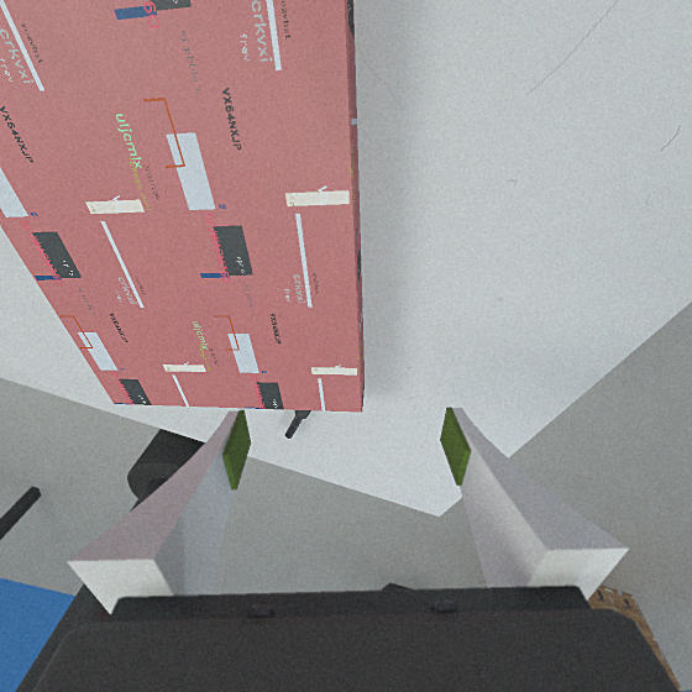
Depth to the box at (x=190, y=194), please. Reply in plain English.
It's 13.5 centimetres away.

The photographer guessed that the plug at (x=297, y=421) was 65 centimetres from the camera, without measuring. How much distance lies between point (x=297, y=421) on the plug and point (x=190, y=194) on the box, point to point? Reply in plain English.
roughly 16.3 centimetres

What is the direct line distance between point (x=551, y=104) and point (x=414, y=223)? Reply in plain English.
My estimate is 6.8 centimetres.

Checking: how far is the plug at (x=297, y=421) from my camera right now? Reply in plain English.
Close to 24.2 centimetres.

